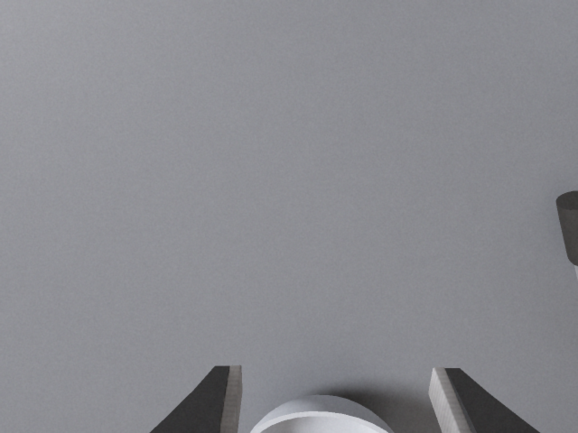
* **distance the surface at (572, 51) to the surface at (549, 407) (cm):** 16
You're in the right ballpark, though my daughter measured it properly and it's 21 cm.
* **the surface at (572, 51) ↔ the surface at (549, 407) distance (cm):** 21
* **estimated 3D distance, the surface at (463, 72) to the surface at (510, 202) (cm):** 7
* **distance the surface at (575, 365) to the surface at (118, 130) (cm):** 28
